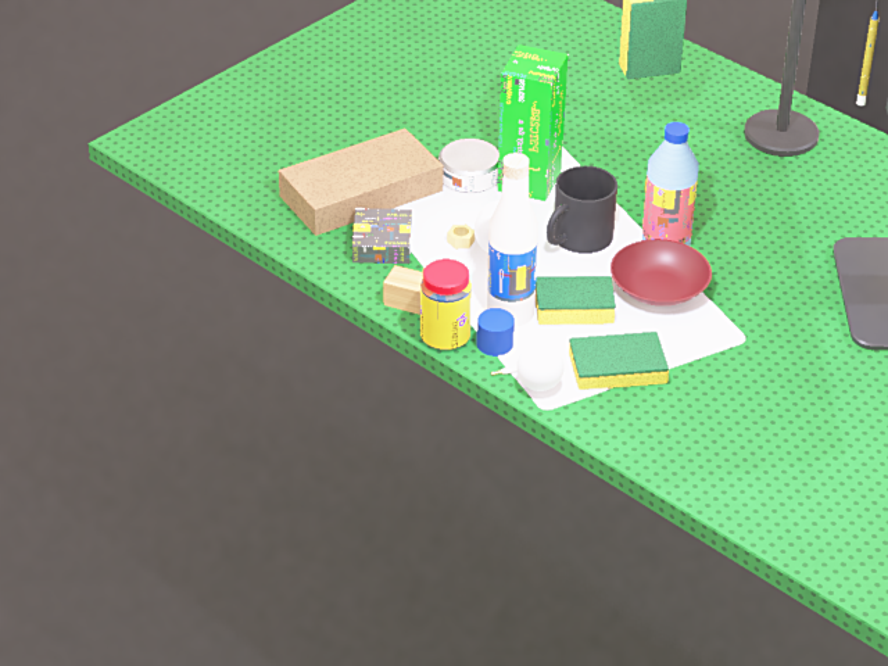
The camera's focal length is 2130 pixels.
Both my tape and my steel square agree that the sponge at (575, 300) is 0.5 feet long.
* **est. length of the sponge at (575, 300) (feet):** 0.5
